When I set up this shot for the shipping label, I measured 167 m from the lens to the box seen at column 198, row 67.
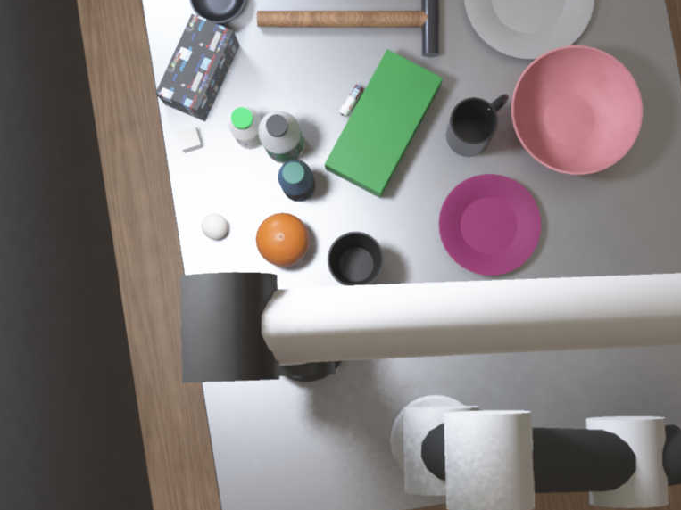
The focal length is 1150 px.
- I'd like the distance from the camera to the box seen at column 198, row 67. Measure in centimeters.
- Roughly 167cm. The 167 m figure must have the wrong number or unit.
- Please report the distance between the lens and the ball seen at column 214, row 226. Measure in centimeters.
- about 168cm
